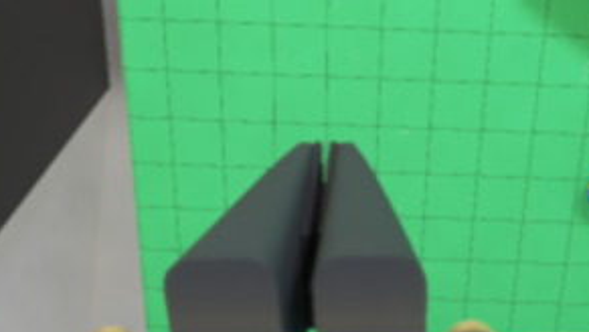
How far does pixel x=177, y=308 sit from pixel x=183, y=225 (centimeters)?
28.3 centimetres.
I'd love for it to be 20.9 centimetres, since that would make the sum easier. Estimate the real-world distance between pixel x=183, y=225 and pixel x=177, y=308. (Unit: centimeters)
28.3 centimetres.
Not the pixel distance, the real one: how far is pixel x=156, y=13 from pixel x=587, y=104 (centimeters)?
16.8 centimetres.
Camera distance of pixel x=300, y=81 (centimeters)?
33.4 centimetres.
